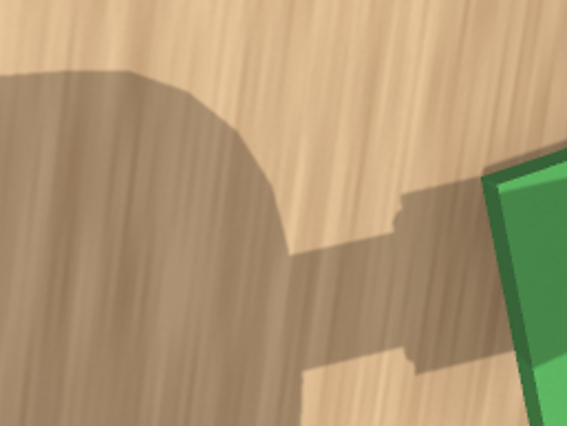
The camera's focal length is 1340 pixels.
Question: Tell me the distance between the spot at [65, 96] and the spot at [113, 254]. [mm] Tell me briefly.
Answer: Around 22 millimetres.

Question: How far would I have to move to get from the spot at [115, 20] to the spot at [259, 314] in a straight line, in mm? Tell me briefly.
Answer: I get 45 millimetres.

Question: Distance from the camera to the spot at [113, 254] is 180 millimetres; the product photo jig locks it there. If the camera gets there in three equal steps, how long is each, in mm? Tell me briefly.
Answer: That would be 60 millimetres.

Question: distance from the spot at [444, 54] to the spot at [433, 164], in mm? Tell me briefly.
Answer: 16 millimetres

